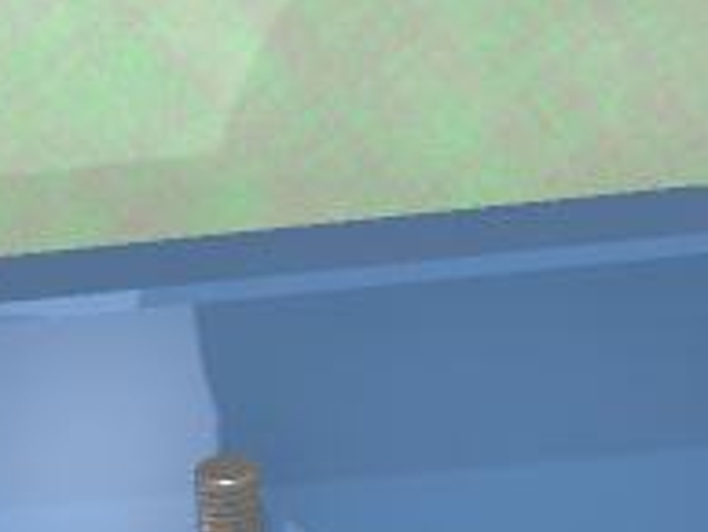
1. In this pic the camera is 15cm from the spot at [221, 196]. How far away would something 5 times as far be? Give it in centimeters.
That would be 75 cm.
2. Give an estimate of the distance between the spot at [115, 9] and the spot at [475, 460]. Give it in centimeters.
Straight line: 7 cm.
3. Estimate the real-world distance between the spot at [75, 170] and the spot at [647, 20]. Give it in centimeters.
It comes to 7 cm.
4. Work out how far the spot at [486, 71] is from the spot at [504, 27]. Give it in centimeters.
0.6 cm
